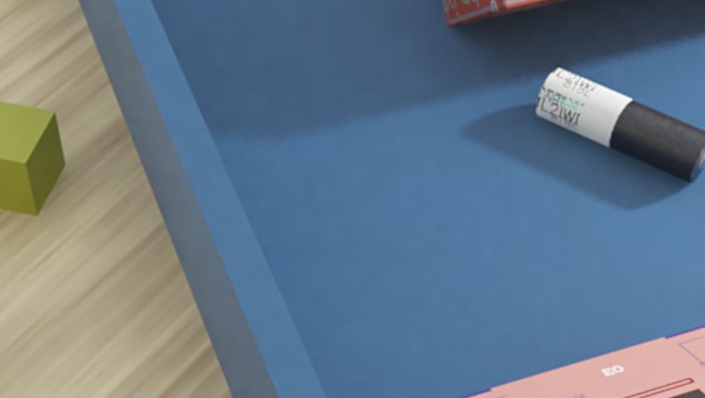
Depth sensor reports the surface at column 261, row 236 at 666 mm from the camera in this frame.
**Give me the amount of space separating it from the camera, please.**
It's 666 mm away.

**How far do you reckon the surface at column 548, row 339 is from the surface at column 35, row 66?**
Straight line: 320 mm.

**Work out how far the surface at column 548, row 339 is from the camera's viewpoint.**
The depth is 624 mm.

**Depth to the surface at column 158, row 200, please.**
That's 677 mm.

